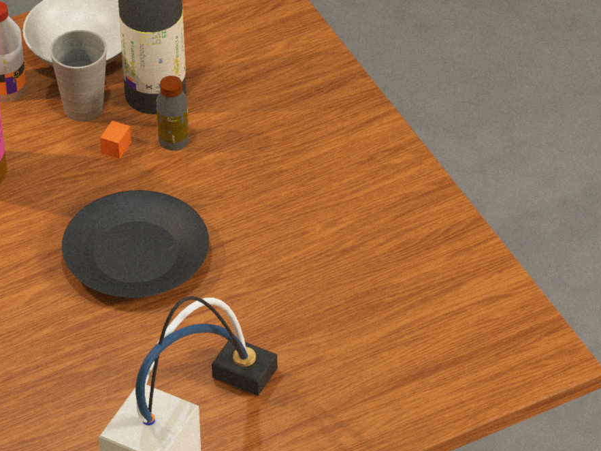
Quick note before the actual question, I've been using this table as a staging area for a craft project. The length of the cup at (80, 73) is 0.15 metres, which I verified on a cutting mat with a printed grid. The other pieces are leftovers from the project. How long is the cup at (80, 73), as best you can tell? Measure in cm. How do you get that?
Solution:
Real size = 15.0 cm (your figure)
There's nothing to calculate: the length is 15.0 cm.
